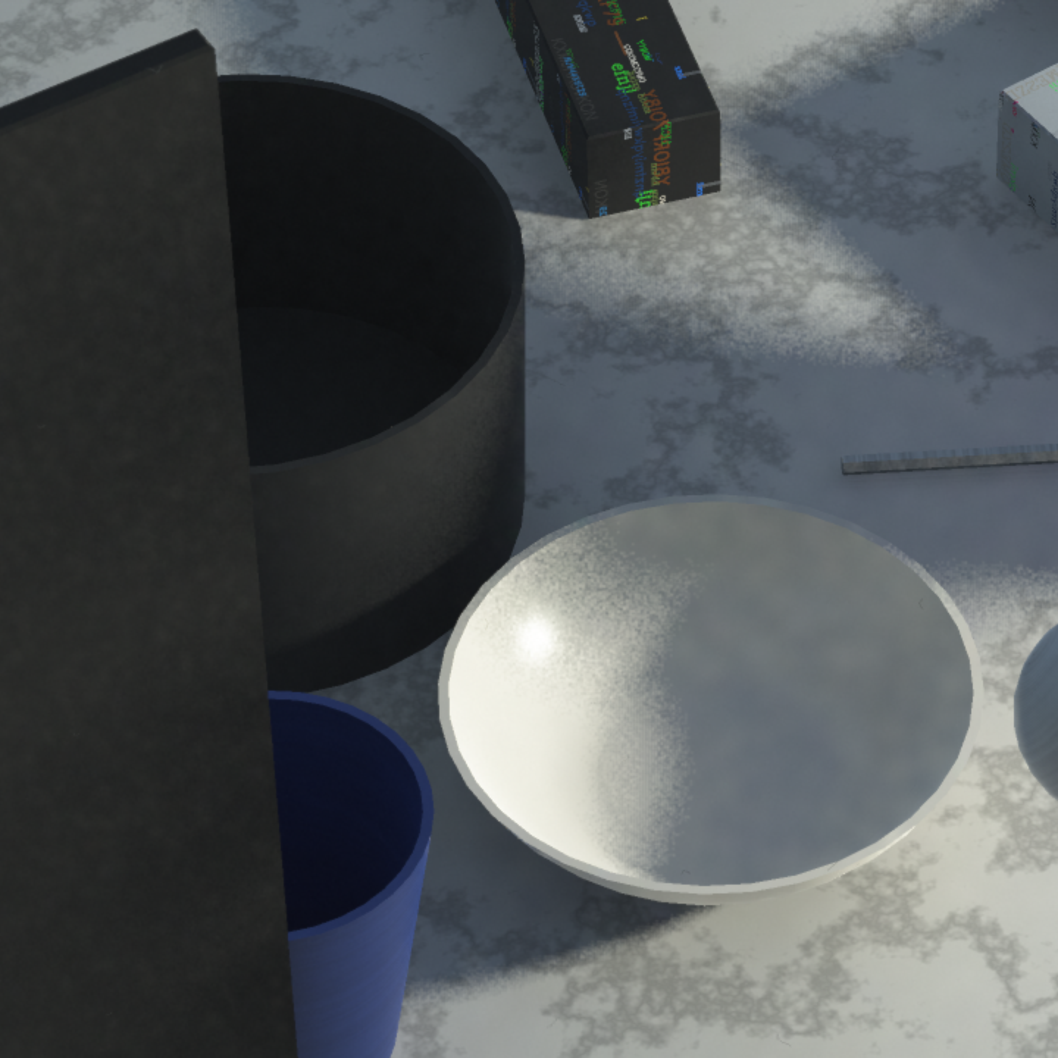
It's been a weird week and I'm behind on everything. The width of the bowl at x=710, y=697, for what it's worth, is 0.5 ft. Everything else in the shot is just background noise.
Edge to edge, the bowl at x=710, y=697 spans 0.5 ft.
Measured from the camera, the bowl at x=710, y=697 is 6 ft away.
